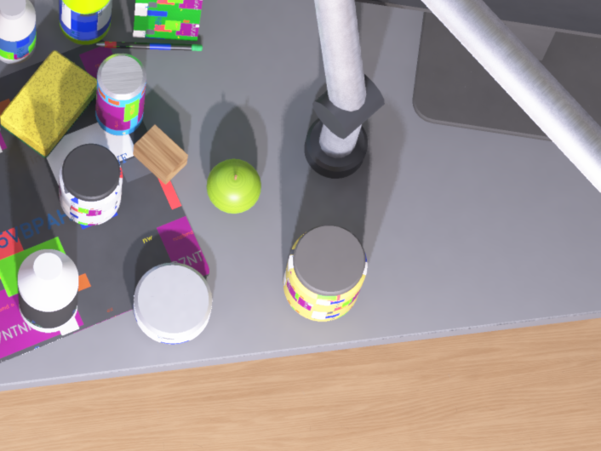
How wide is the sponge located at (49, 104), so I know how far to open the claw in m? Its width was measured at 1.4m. About 0.07m, going by the photo. Is 1.4m a typo?
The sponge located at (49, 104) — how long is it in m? 0.11m
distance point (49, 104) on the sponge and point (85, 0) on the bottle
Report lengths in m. 0.14m
